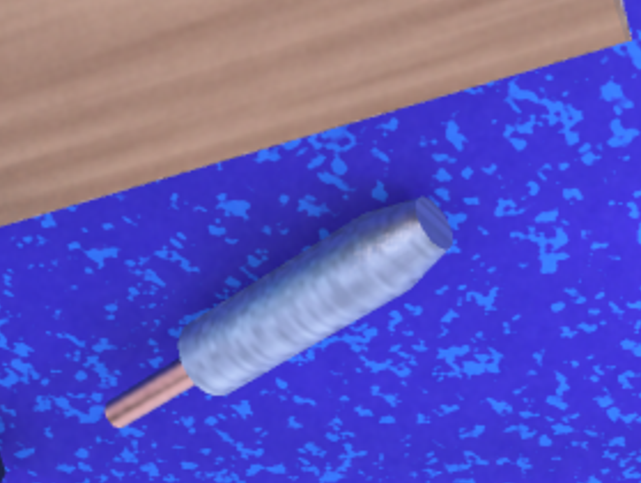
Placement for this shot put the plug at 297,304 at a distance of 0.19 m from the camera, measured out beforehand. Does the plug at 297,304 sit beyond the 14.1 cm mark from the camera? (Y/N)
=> Y
